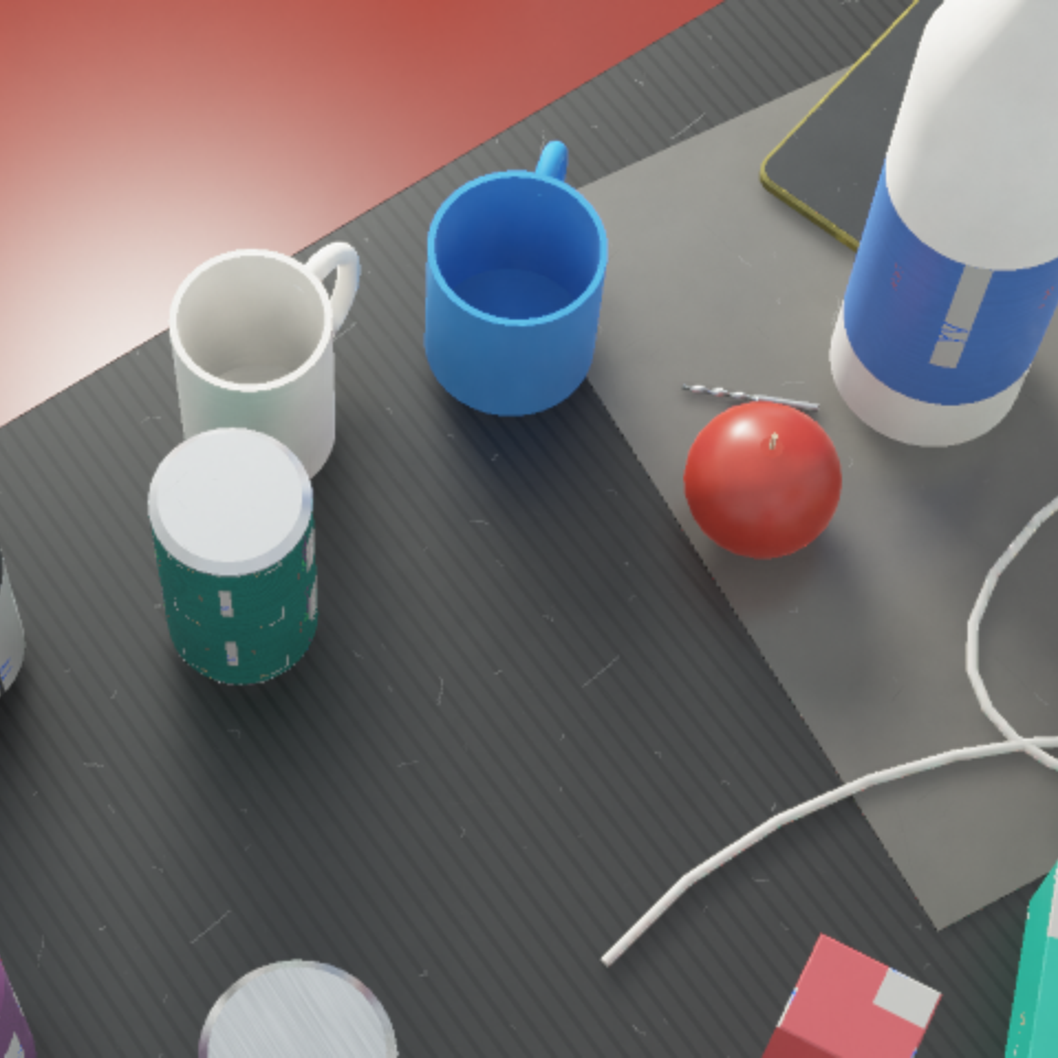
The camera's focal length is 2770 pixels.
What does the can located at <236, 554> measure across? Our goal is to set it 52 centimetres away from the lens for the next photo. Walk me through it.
Distance from the camera ≈ 112.1 cm
Edges: (160, 569), (314, 543)
Span in pixels = √((314 − 160)² + (569 − 543)²) = 156 px
Real span = distance from the camera × span in pixels / focal length = 112.1 × 156 / 2770 = 6.3 cm
